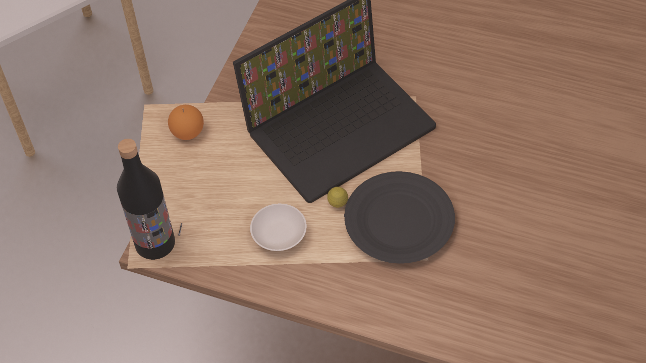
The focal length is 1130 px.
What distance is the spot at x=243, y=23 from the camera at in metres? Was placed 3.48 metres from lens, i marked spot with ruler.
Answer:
3.48
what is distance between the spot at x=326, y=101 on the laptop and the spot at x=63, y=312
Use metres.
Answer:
1.02
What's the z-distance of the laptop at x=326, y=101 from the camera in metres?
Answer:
2.34
